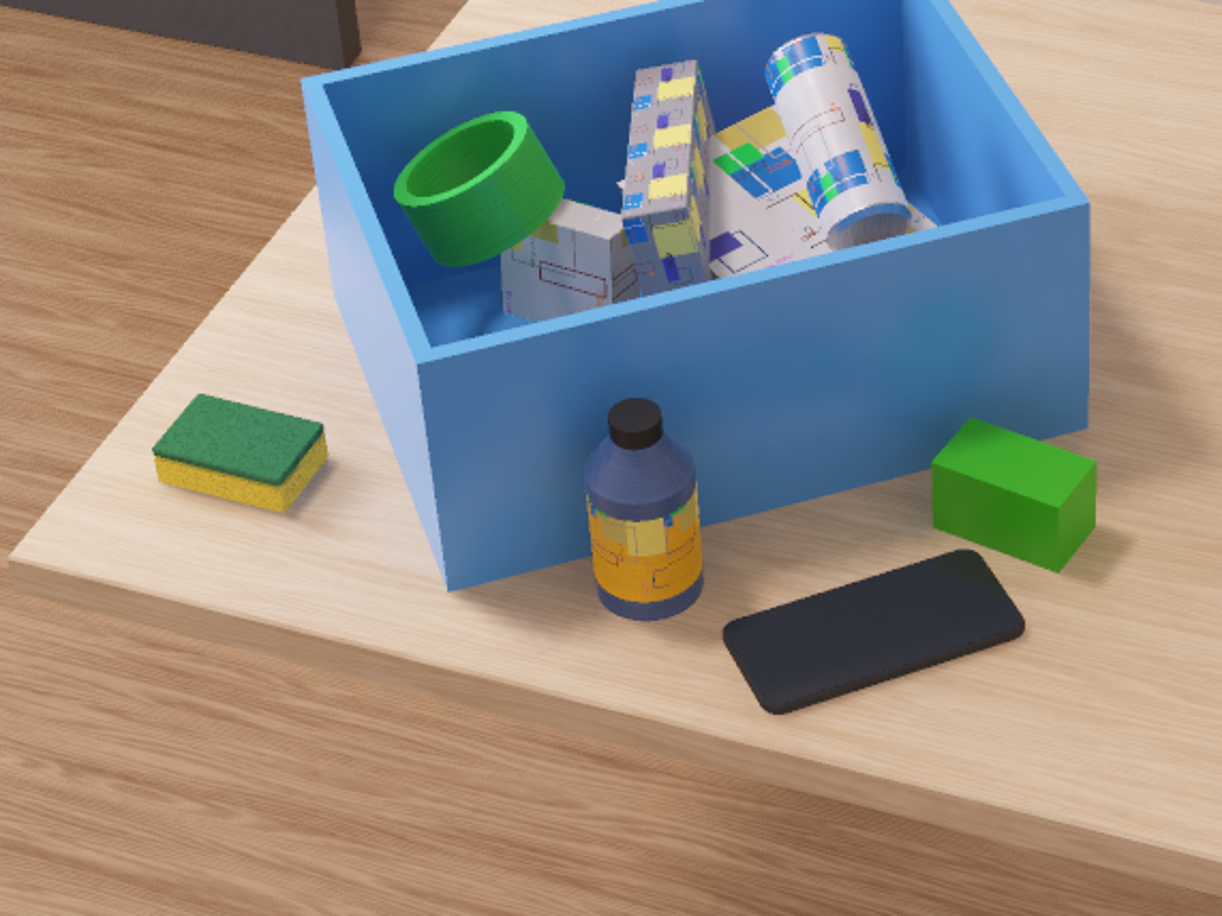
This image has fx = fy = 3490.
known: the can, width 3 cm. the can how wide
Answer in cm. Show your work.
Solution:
Real size = 3.0 cm (from the question)
So the width is 3.0 cm.
